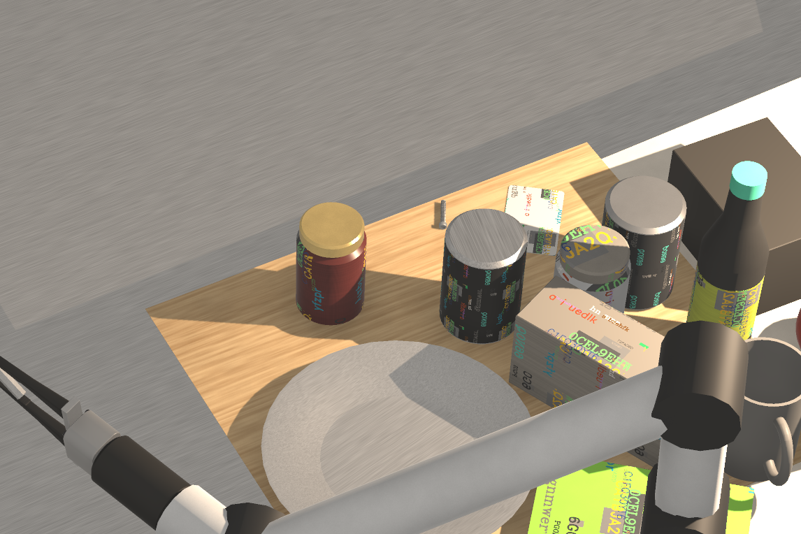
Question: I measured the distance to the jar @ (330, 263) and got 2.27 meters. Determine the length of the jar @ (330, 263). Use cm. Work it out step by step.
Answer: Distance from the camera = 227.0 cm (as stated)
Opposite edges: (330, 324), (332, 202)
Size in pixels = √((332 − 330)² + (324 − 202)²) = 122 px
Focal length ≈ 2500 px
Physical size = distance from the camera × size in pixels / focal length = 227.0 × 122 / 2500 = 11.1 cm
